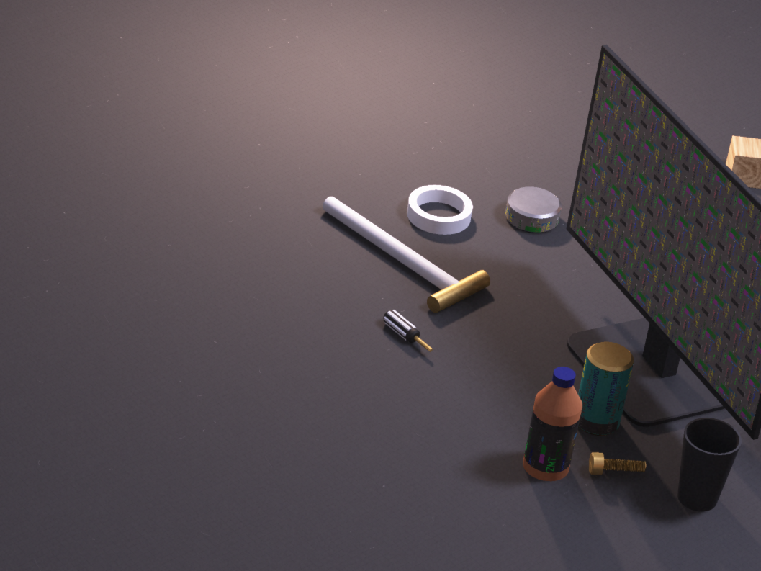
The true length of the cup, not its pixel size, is 0.4ft.
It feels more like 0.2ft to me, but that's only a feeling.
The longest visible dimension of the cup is 0.4ft.
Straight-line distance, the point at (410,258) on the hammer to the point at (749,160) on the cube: 2.1ft.
